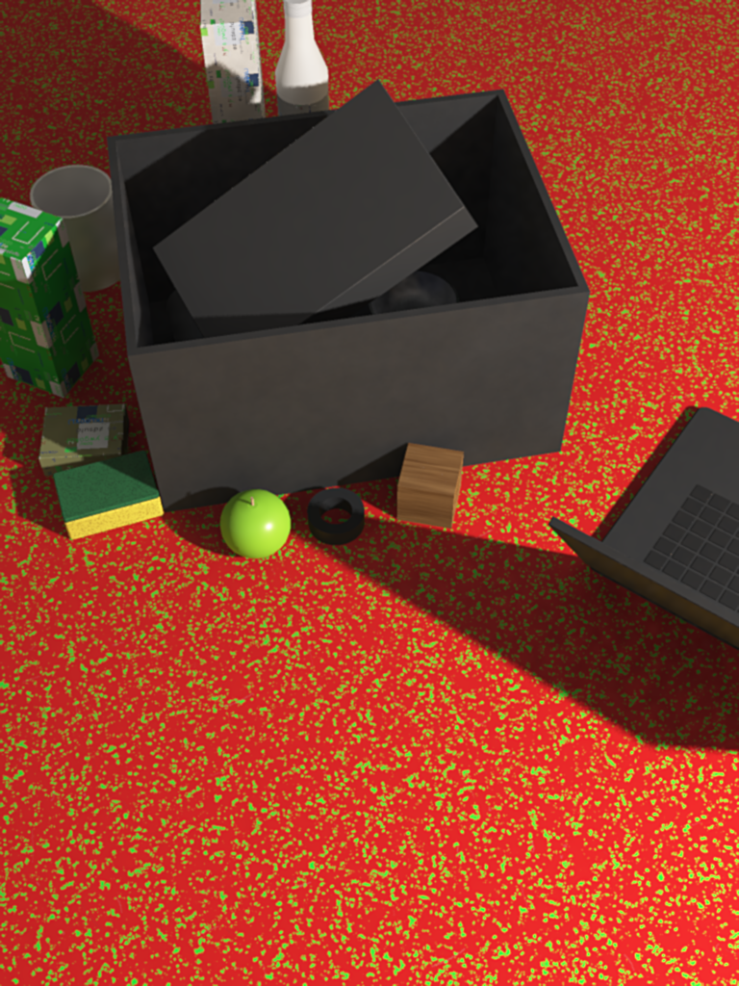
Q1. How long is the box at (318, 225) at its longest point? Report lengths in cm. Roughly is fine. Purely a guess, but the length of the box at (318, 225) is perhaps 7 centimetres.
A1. 26 centimetres.

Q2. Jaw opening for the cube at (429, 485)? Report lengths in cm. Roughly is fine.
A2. 6 centimetres.

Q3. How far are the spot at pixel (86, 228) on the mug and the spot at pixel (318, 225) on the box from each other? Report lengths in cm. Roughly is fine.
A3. 34 centimetres.

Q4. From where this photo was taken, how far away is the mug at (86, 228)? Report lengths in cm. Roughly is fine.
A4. 132 centimetres.

